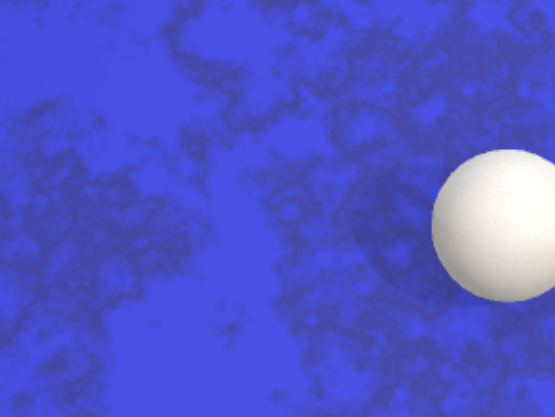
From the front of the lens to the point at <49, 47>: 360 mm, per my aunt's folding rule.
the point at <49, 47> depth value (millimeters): 360
